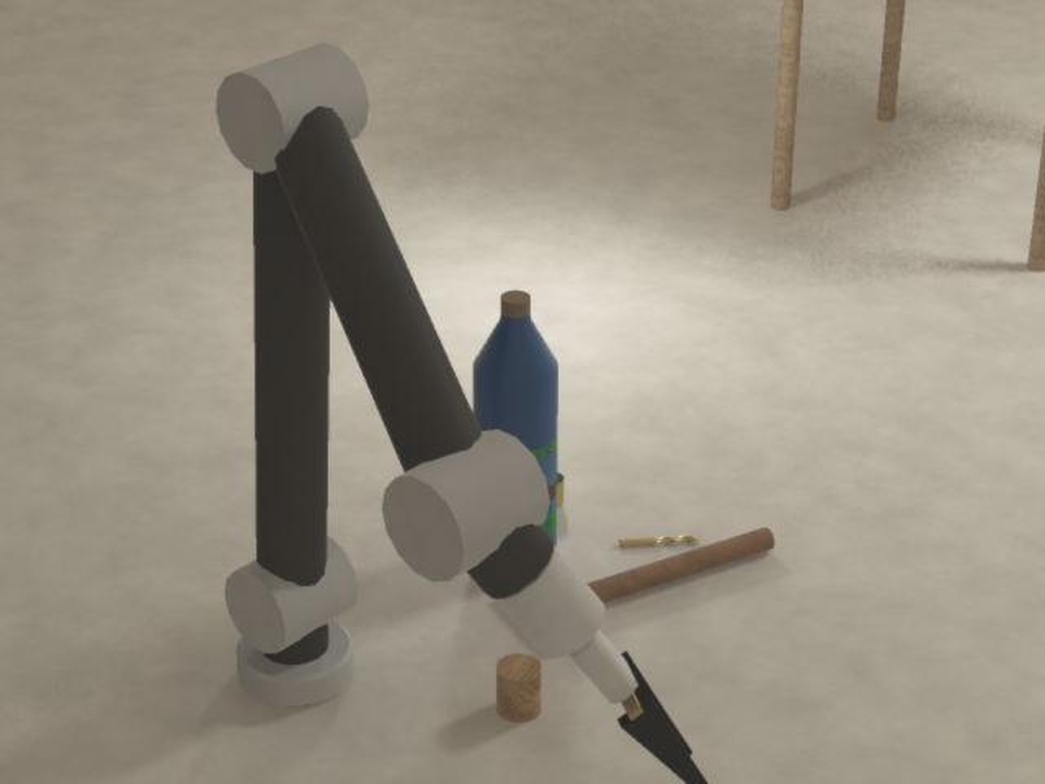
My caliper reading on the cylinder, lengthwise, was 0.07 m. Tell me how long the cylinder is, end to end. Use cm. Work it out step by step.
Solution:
True size = 7.0 cm, as given
No estimate is needed, so the answer is 7.0 cm.
